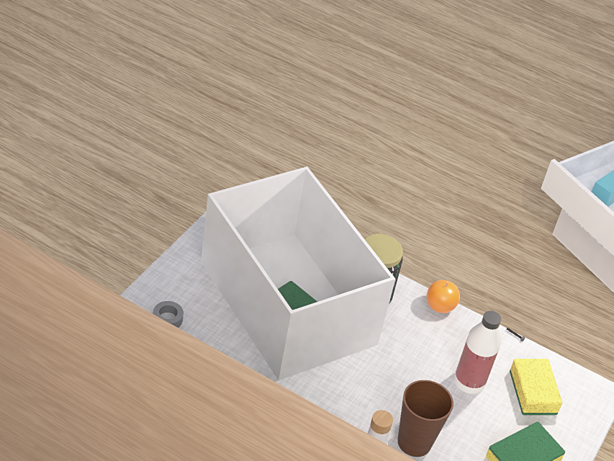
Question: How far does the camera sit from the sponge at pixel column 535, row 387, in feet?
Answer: 6.8 ft.

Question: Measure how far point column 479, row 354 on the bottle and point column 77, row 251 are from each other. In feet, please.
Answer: 4.6 ft.

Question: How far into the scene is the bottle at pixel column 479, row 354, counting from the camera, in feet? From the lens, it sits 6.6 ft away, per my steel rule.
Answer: 6.6 ft.

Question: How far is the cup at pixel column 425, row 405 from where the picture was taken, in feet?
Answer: 6.5 ft.

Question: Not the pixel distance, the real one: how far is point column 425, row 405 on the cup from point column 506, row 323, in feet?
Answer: 3.9 ft.

